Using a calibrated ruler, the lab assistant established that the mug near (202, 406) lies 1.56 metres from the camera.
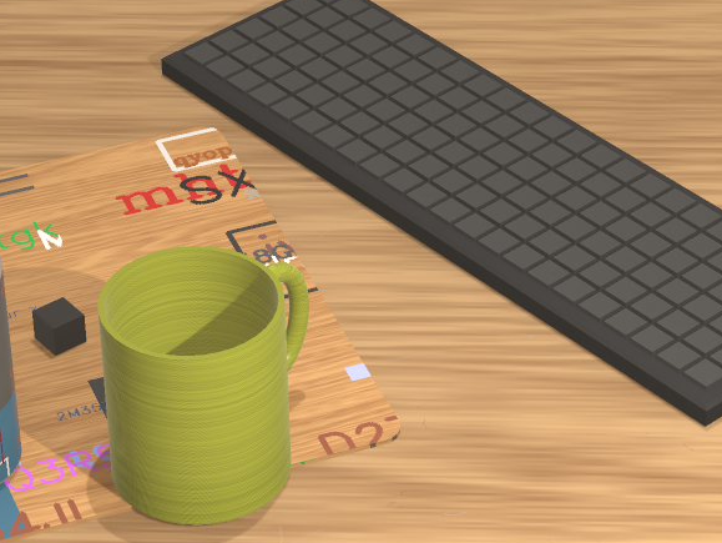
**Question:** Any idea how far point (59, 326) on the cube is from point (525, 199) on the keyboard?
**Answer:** around 0.27 metres

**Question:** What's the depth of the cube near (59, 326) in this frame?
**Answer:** around 1.7 metres

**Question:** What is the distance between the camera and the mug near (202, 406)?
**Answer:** 1.56 metres

